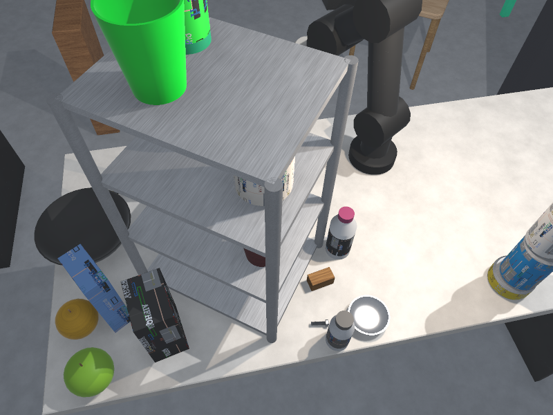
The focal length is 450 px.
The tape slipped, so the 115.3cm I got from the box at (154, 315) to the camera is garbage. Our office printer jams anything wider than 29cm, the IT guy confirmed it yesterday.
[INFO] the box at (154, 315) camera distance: 69cm
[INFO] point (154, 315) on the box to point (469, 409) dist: 134.3cm
